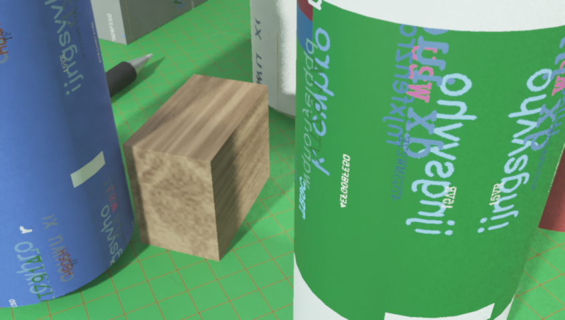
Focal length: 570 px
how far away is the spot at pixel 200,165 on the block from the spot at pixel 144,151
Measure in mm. 20 millimeters
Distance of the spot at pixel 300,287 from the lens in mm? 152 millimeters
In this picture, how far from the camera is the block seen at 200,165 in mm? 185 millimeters
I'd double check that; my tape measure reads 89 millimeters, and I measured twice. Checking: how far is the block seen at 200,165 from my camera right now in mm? 89 millimeters
